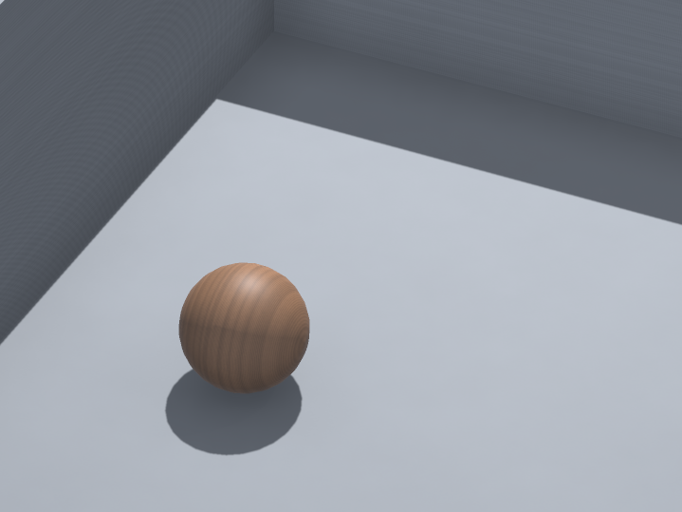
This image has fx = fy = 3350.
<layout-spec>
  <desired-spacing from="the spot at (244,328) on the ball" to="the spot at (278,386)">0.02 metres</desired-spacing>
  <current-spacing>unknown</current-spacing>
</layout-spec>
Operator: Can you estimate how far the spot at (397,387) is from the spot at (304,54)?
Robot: They're about 0.27 metres apart.
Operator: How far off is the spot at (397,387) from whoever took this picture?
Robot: 1.46 metres, roughly.
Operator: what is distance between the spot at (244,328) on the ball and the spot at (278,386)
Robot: They're about 0.05 metres apart.
